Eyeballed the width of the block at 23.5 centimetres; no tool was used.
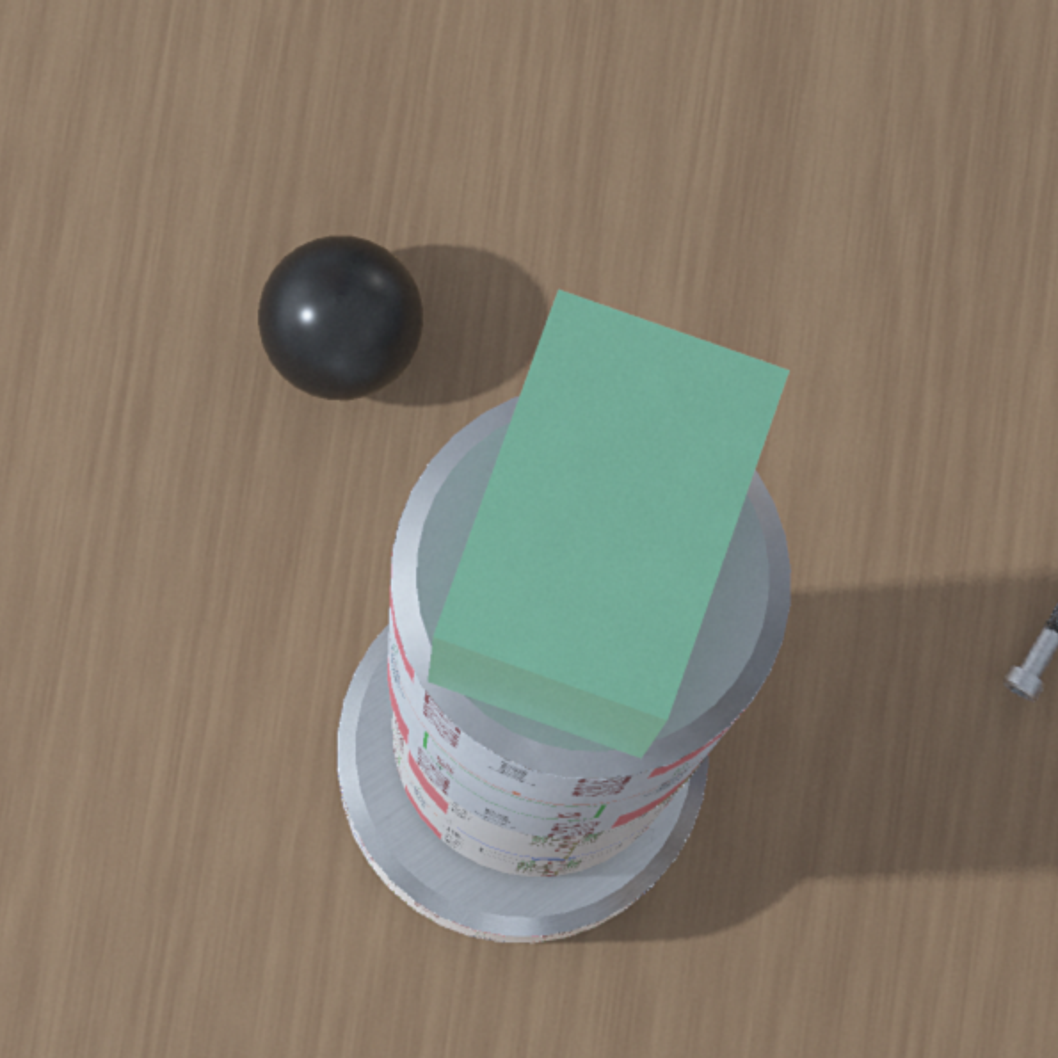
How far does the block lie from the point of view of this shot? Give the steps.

True size ≈ 3.7 cm
Opposite edges: (488, 484), (721, 566)
Size in the image = sqrt((721 - 488)^2 + (566 - 484)^2) = 247 px
Focal length ≈ 3750 px
Distance = focal length * true size / size in the image = 3750 * 3.7 / 247 = 56.2 cm
